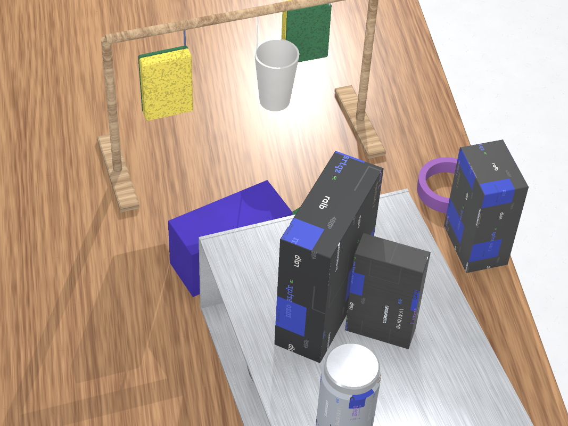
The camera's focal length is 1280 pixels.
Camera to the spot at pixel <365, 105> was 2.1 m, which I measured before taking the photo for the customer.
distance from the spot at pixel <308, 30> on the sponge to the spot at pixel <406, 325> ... 0.5 m.
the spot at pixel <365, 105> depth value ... 2.1 m.
